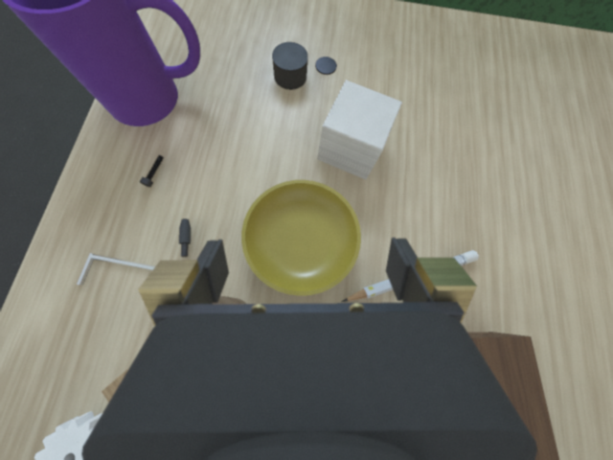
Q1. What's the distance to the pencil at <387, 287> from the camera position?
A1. around 20.8 cm

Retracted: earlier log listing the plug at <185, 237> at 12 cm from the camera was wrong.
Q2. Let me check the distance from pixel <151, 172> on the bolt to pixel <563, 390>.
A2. around 36.7 cm

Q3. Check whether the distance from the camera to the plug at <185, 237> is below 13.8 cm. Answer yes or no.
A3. no

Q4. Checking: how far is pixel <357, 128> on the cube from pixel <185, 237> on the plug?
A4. around 15.7 cm

